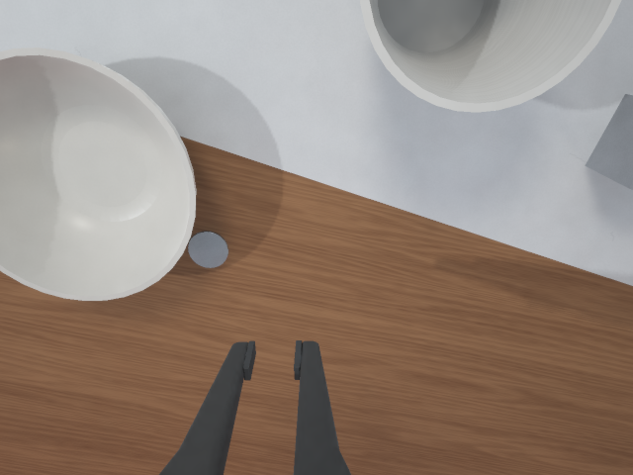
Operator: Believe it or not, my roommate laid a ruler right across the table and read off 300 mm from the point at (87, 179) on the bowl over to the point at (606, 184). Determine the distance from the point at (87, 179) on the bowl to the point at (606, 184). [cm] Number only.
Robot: 30
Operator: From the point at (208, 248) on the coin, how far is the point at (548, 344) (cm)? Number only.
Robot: 23.7
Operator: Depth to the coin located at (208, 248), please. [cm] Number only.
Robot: 28.3
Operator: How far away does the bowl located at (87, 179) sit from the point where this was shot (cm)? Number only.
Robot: 26.3
